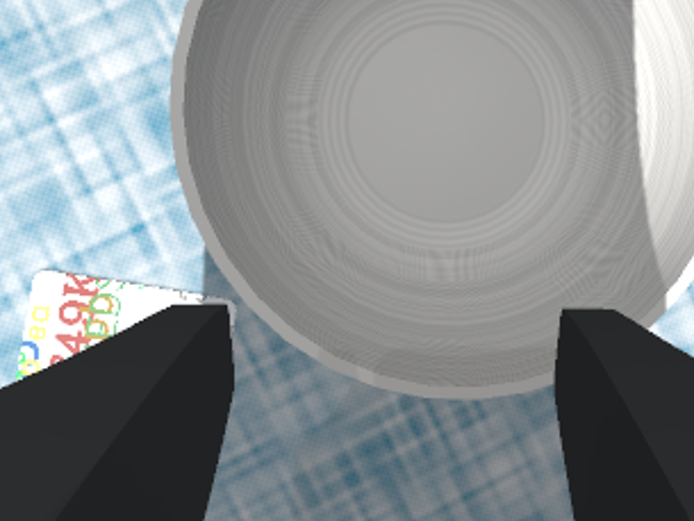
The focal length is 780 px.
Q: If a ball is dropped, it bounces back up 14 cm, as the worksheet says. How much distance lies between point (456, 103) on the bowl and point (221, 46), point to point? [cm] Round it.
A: 7
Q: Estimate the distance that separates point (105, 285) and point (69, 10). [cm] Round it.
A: 7
